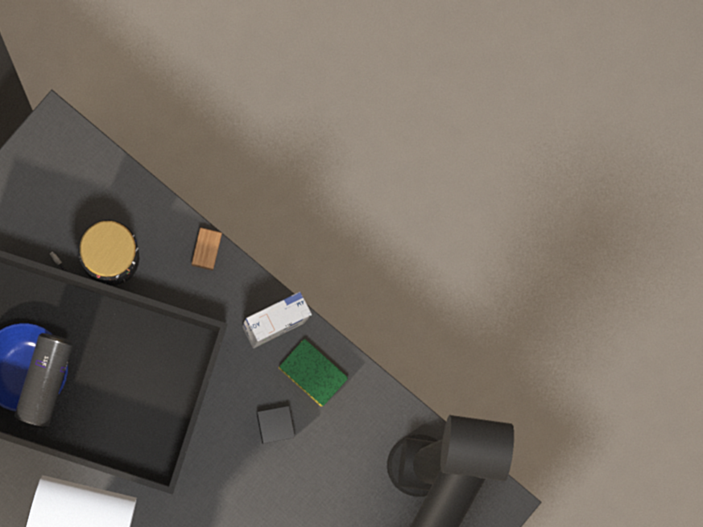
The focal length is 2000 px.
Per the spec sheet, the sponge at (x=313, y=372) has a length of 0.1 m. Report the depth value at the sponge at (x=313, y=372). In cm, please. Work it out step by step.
Actual span ≈ 10.0 cm (given)
Edges: (291, 353), (334, 392)
Span in pixels = sqrt((334 - 291)^2 + (392 - 353)^2) = 58 px
Distance from the camera = focal length * actual span / span in pixels = 2000 * 10.0 / 58 = 344.8 cm
